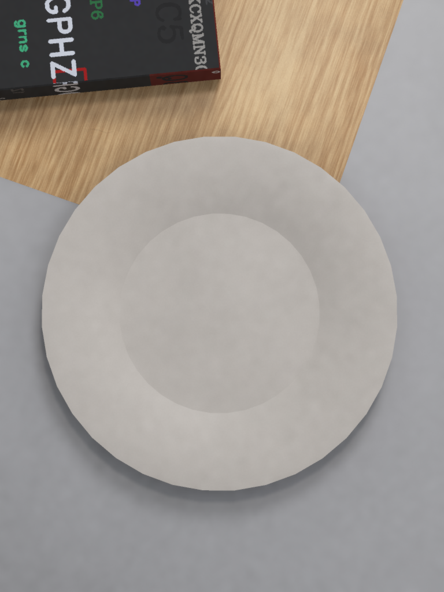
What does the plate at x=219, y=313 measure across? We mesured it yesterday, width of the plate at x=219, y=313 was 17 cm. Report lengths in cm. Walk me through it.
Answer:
Actual size ~ 17.0 cm (given)
There's nothing to calculate: the width is 17.0 cm.
